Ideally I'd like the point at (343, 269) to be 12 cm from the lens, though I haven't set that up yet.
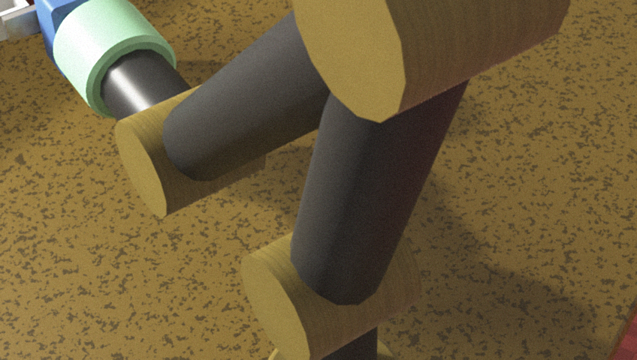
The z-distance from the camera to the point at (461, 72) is 33 cm.
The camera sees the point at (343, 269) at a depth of 46 cm.
